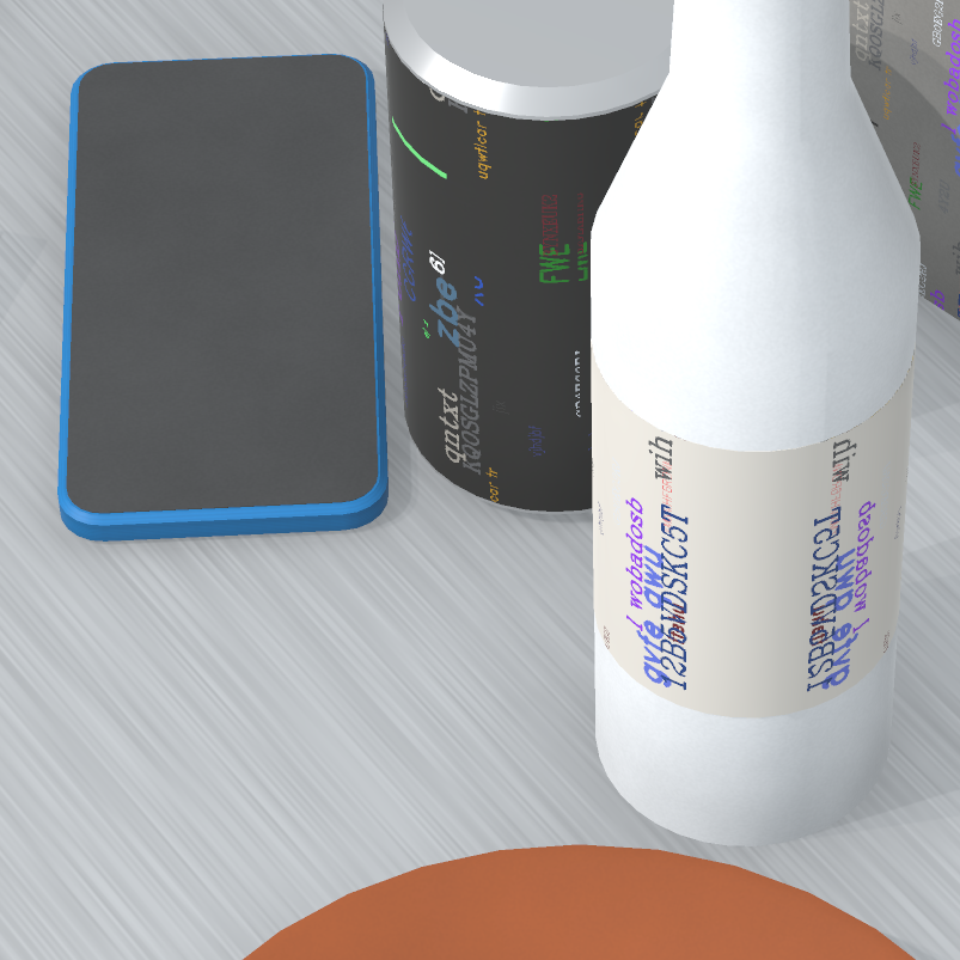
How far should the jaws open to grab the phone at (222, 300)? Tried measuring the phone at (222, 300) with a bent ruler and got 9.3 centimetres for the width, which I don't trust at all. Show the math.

Depth ~ 101.1 cm
Edges: (63, 302), (382, 292)
Apparent size = sqrt((382 - 63)**2 + (302 - 292)**2) = 319 px
Focal length ~ 4630 px
Physical size = depth * apparent size / focal length = 101.1 * 319 / 4630 = 7.0 cm
